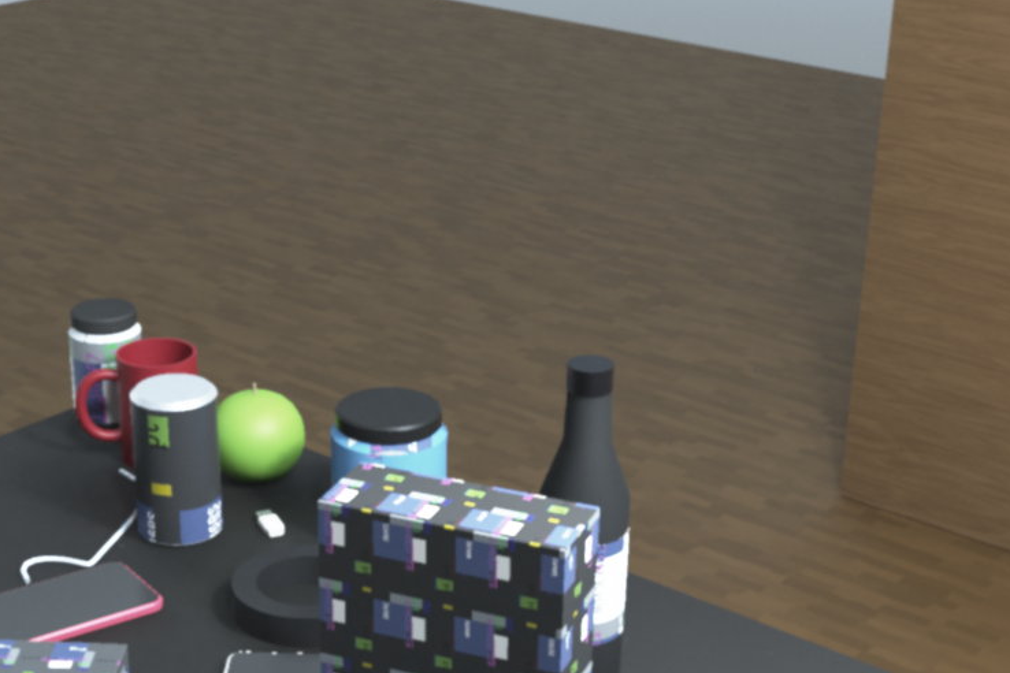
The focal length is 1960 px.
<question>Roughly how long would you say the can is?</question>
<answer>about 13.3 centimeters</answer>
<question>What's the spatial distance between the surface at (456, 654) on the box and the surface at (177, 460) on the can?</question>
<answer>about 42.2 centimeters</answer>
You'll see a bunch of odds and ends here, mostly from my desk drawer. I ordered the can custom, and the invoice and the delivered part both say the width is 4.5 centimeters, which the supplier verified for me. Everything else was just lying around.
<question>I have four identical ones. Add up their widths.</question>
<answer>18 centimeters</answer>
